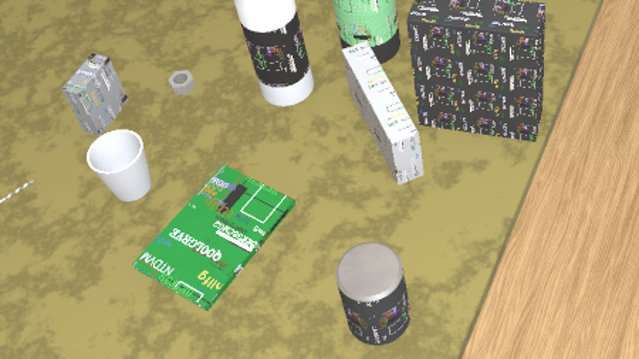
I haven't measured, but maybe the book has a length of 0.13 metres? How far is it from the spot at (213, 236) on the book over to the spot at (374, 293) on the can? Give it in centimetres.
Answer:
28.1 cm
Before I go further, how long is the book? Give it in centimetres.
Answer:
17.1 cm
